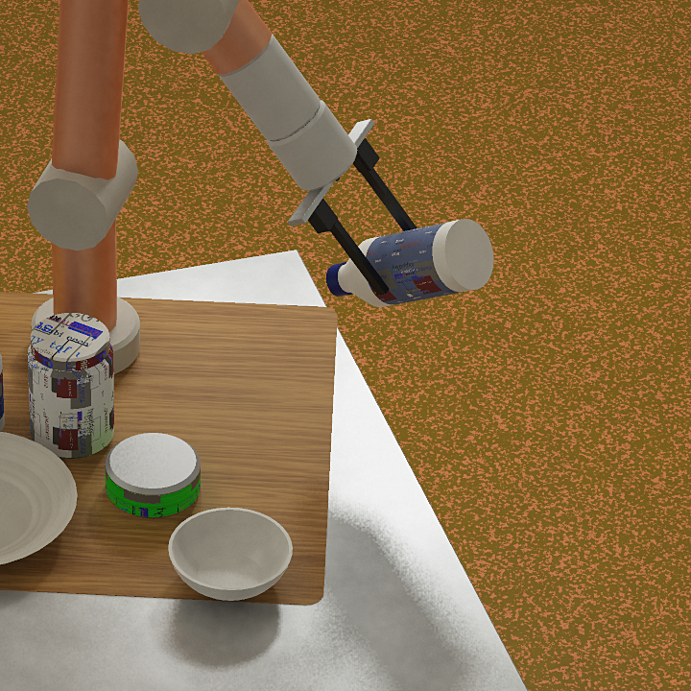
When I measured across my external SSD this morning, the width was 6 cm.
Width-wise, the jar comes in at 7 cm.
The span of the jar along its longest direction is 13 cm.
